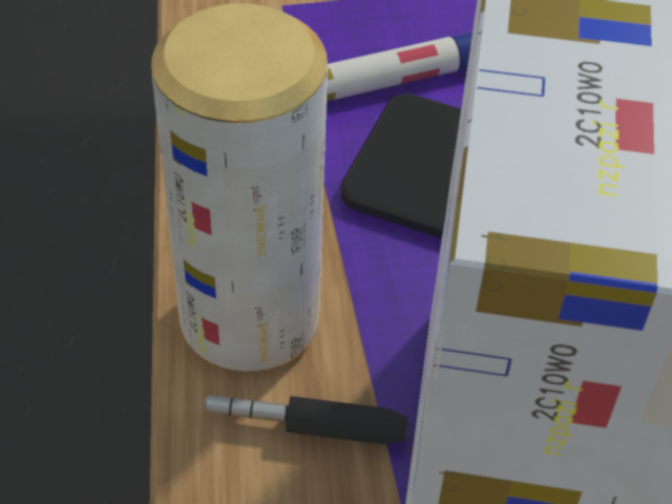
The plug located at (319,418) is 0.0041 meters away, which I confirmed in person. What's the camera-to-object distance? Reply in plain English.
That 0.0041 meters doesn't fit this picture. I'd estimate 0.418 meters.
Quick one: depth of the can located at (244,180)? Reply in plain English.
It's about 0.363 meters away.
